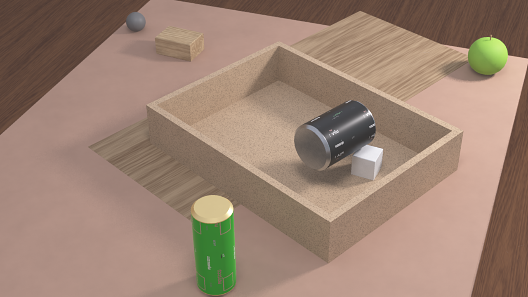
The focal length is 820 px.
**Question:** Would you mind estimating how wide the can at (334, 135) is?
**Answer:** Something like 7.2 centimeters.

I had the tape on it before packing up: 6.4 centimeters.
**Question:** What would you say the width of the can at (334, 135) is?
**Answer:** You said it's 6.4 centimeters.

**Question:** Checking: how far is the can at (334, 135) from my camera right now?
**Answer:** 105.7 centimeters from the camera.

